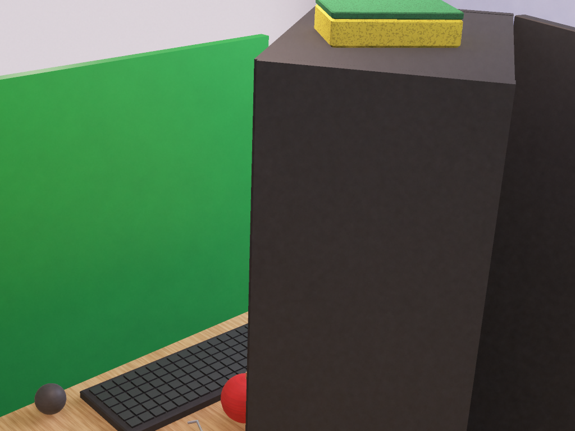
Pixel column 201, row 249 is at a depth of 1681 millimetres.
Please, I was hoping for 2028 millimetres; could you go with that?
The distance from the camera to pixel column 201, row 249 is 1681 millimetres.
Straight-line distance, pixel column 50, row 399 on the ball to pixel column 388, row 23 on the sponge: 746 millimetres.
